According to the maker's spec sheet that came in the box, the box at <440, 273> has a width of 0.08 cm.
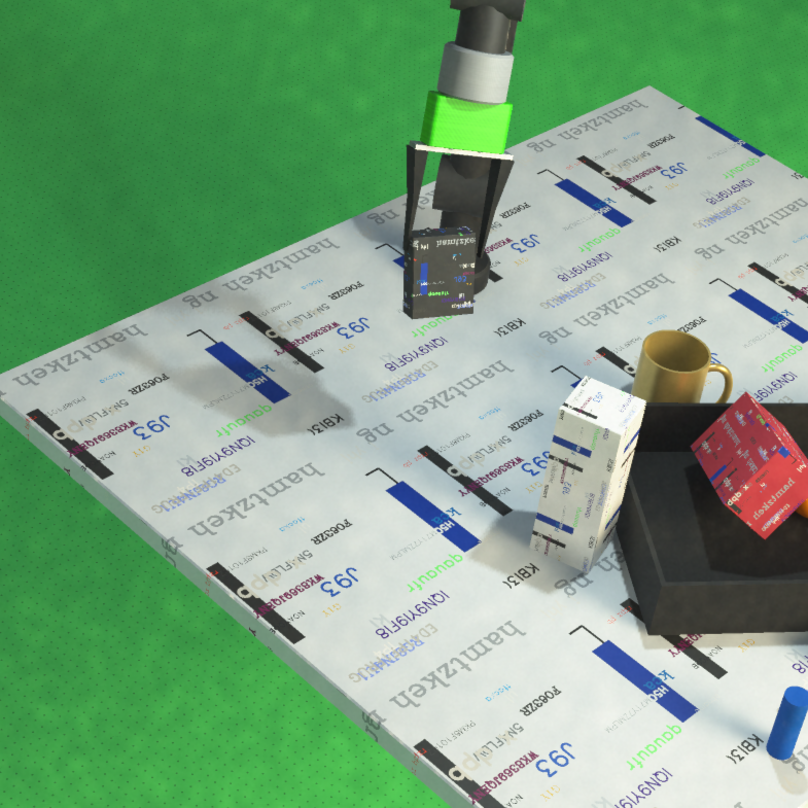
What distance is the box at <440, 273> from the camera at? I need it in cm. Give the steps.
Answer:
0.08 cm can't be right, so I'll go by the picture.
Actual size ≈ 7.8 cm
Opposite edges: (404, 272), (473, 272)
Size in the image = 473 − 404 = 69 px
Focal length ≈ 2000 px
Distance from the camera = focal length × actual size ÷ size in the image = 2000 × 7.8 ÷ 69 = 226.1 cm
